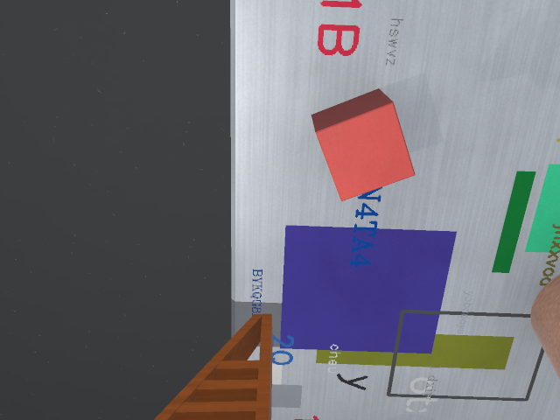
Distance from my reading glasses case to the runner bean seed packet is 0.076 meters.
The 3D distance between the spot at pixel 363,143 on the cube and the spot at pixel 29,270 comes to 0.92 meters.
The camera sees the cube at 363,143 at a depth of 0.158 meters.
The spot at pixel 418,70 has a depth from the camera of 0.174 meters.
